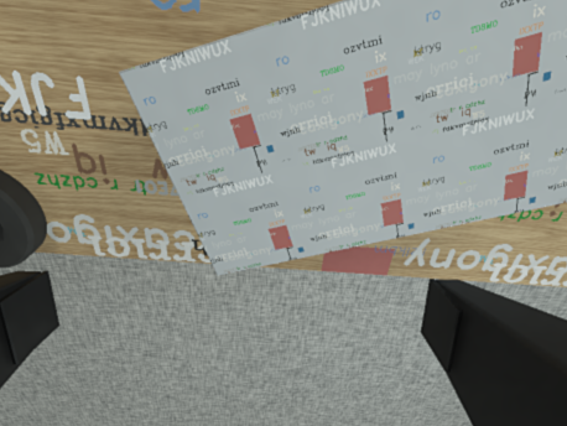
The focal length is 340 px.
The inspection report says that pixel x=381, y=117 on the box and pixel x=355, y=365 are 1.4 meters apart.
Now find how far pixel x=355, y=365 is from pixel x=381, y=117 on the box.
1.4 meters
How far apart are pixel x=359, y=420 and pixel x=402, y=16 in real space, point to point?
About 1.787 meters
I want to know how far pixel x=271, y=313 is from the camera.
About 1.205 meters
